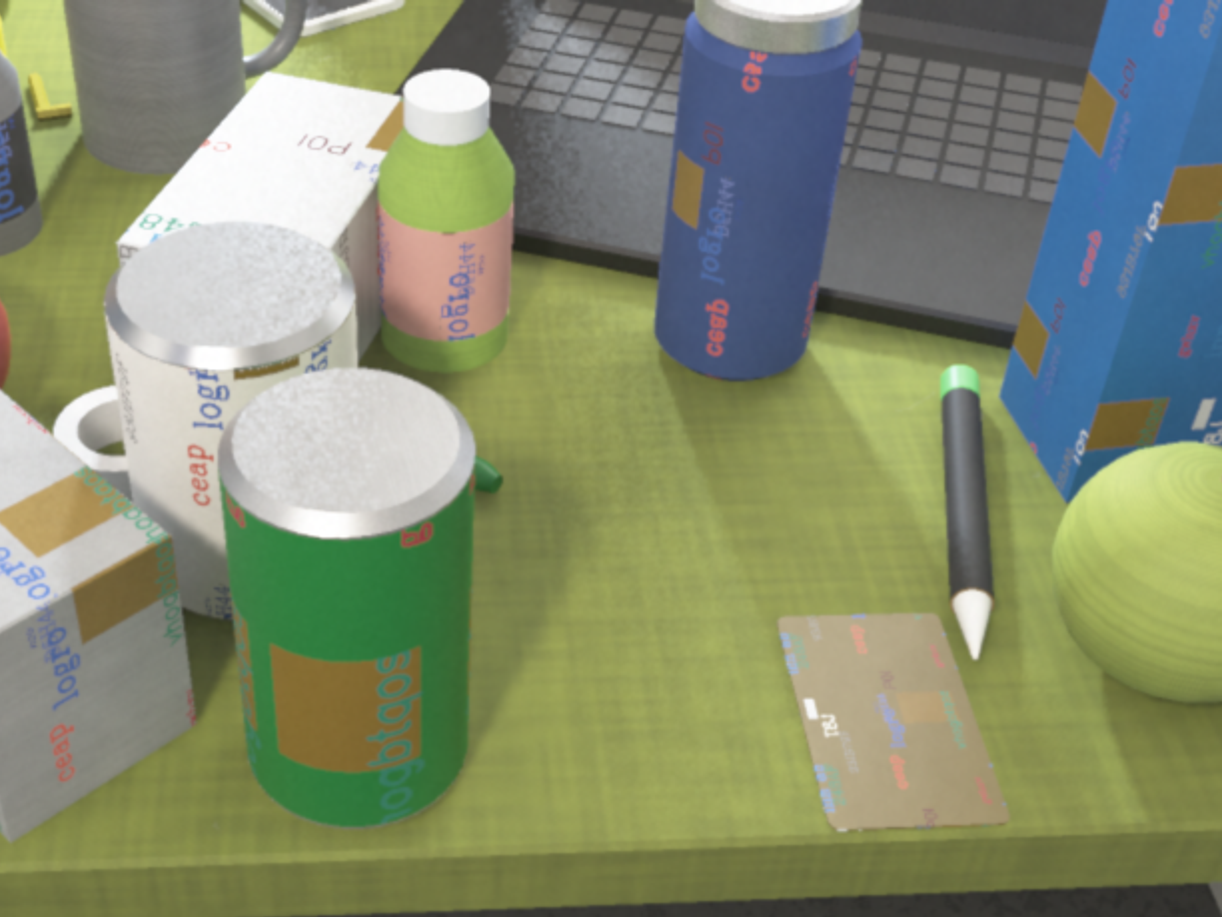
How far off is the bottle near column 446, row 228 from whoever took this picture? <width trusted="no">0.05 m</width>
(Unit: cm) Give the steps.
True size ≈ 4.8 cm
Endpoints: (380, 220), (512, 220)
Apparent size = 512 − 380 = 132 px
Focal length ≈ 1740 px
Depth = focal length × true size ÷ apparent size = 1740 × 4.8 ÷ 132 = 63.3 cm
